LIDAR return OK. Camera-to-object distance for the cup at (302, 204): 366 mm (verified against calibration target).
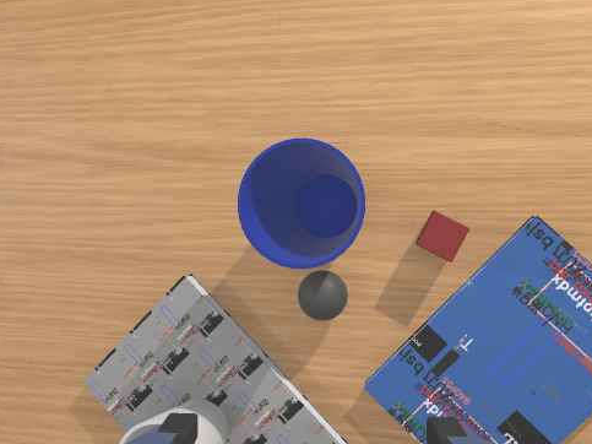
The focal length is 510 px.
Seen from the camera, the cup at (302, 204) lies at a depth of 366 mm.
